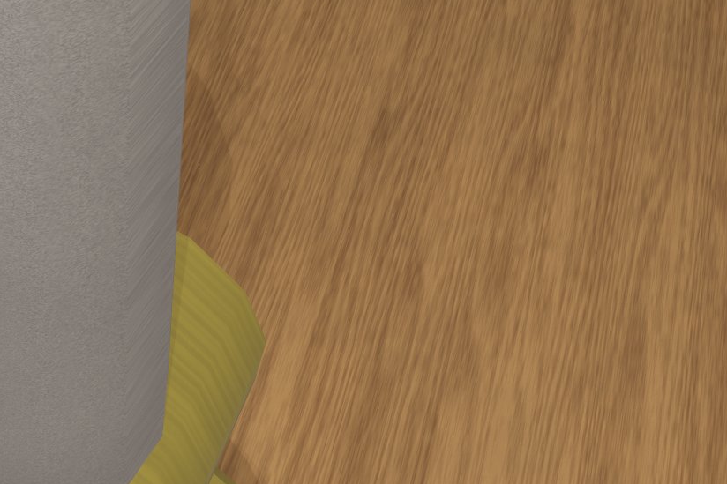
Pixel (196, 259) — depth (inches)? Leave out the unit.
14.5
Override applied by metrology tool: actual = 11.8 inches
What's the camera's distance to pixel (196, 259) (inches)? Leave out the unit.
11.8
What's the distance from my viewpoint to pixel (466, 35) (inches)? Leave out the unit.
22
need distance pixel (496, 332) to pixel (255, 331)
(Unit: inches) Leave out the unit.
6.4
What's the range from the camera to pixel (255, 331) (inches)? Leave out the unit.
12.5
